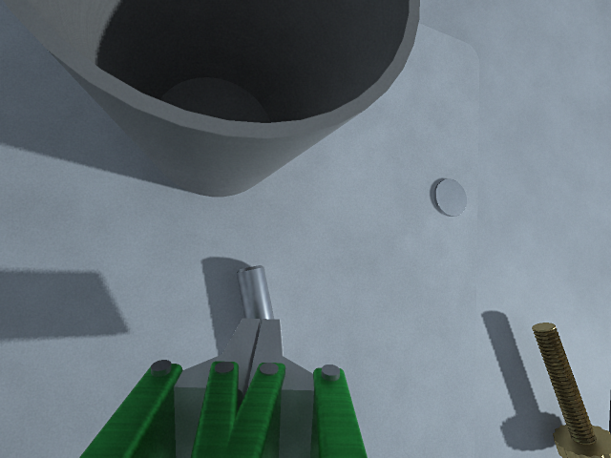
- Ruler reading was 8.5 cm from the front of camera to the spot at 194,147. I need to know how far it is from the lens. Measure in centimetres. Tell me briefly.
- Based on your figure, 8.5 cm.
